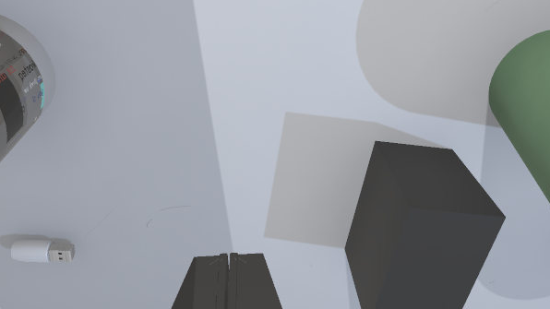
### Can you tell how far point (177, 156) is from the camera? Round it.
Looks like 25 cm.

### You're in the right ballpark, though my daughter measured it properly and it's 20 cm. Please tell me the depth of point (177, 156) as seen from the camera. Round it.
Depth: 20 cm.

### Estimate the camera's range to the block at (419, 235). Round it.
Depth: 17 cm.

